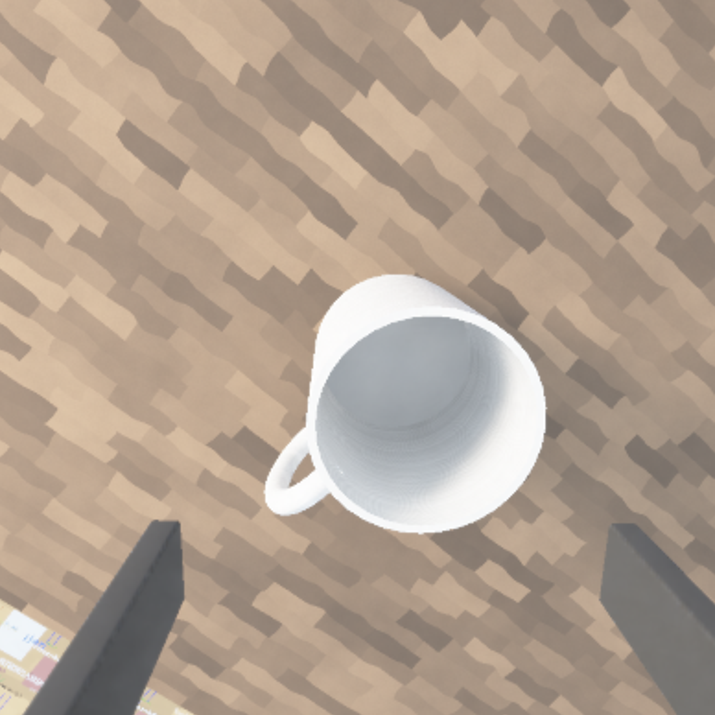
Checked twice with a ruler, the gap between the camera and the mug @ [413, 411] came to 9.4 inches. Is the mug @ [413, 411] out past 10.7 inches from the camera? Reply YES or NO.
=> NO
